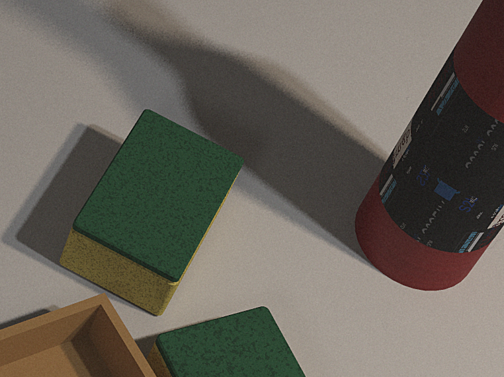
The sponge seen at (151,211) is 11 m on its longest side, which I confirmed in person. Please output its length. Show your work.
11 m can't be right, so I'll go by the picture.
Depth ≈ 91.7 cm
Edges: (106, 288), (192, 132)
Apparent size = sqrt((192 - 106)^2 + (288 - 132)^2) = 178 px
Focal length ≈ 1630 px
Actual size = depth * apparent size / focal length = 91.7 * 178 / 1630 = 10.0 cm
